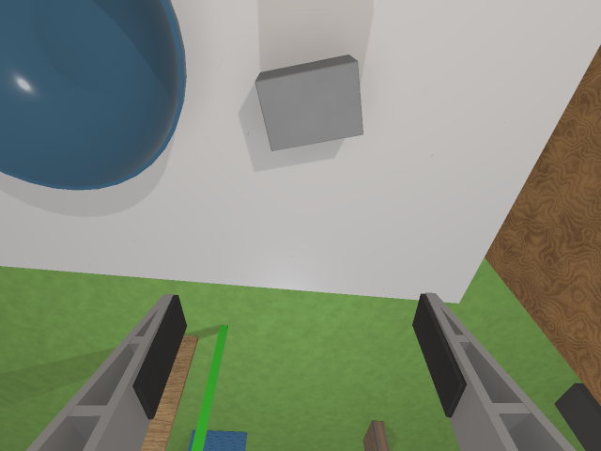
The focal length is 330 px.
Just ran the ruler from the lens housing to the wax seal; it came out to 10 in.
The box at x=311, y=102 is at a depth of 9 in.
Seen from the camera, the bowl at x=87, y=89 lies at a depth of 11 in.
